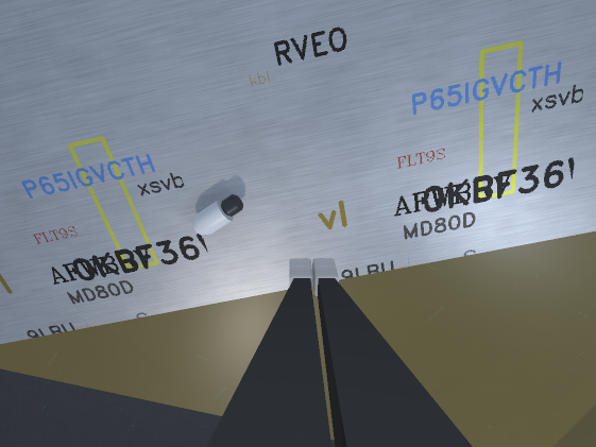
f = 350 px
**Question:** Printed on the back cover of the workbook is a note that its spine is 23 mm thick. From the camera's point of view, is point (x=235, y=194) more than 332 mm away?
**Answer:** nope

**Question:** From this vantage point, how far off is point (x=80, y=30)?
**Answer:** Roughly 229 mm from the viewpoint.

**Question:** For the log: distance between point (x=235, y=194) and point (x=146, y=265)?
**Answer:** I get 105 mm.

